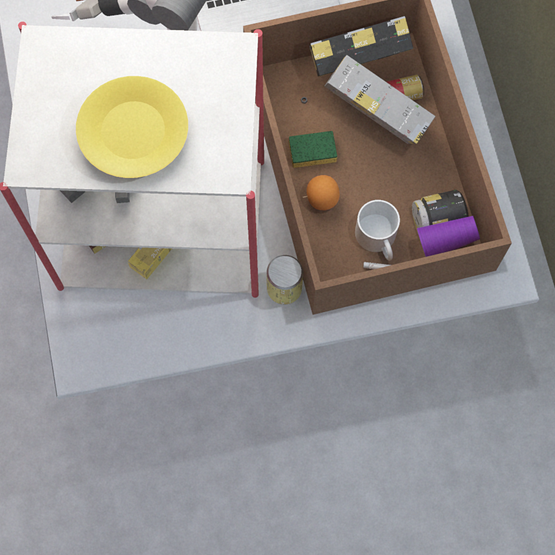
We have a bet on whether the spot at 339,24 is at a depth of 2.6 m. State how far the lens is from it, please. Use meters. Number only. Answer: 2.51
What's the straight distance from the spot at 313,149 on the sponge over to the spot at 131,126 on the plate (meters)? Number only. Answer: 0.64
